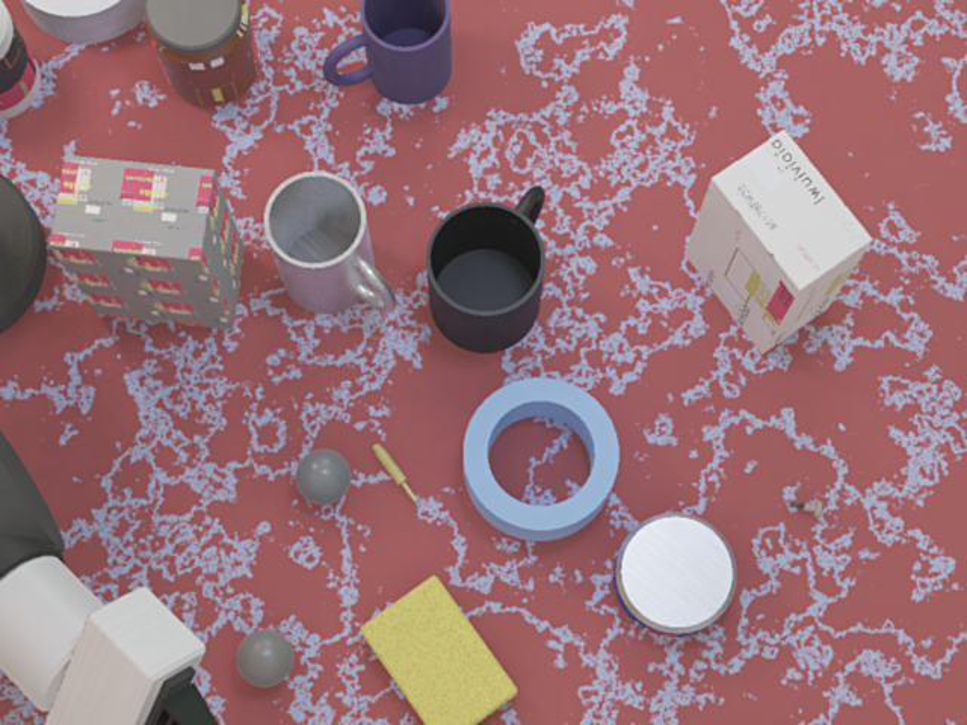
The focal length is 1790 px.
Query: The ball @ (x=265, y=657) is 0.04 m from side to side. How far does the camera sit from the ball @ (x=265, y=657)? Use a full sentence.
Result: Along the camera's viewing axis, the ball @ (x=265, y=657) is 1.28 m out.
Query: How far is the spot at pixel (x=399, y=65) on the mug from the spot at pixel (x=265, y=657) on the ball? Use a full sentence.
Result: The spot at pixel (x=399, y=65) on the mug and the spot at pixel (x=265, y=657) on the ball are 0.45 m apart.
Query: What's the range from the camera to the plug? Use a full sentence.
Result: Relative to the camera, the plug sits at a depth of 1.35 m.
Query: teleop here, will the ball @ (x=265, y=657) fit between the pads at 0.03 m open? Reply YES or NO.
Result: NO
